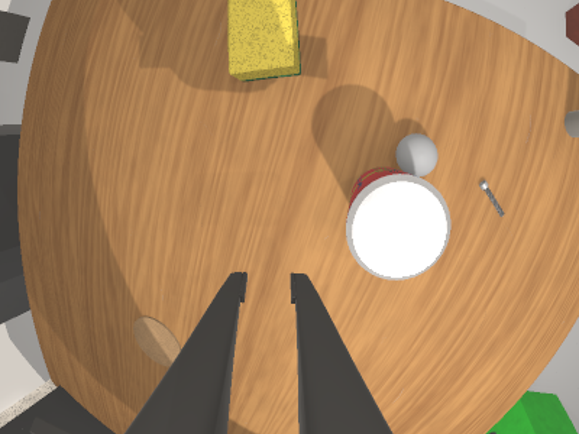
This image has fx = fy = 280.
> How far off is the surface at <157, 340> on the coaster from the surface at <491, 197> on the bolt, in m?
Straight line: 0.498 metres.
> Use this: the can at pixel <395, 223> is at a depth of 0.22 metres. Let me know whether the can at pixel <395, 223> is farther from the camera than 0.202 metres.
yes
